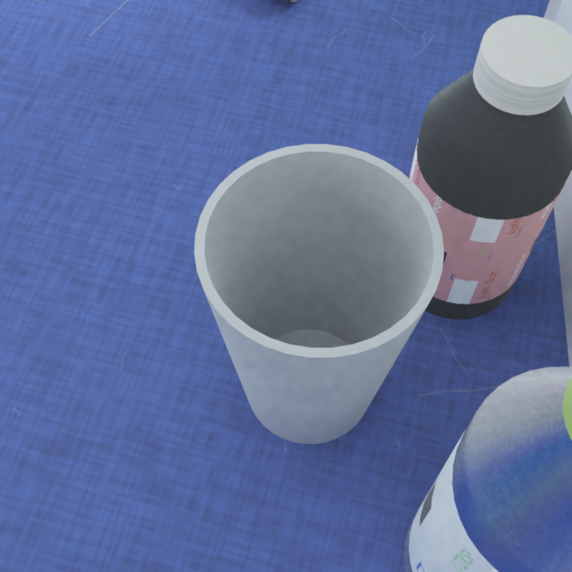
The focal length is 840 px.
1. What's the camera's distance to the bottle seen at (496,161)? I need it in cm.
27.7 centimetres.
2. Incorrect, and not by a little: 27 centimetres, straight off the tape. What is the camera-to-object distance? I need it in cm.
27 centimetres.
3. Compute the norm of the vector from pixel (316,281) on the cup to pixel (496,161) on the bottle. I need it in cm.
8.4 centimetres.
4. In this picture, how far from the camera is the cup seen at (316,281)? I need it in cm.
32 centimetres.
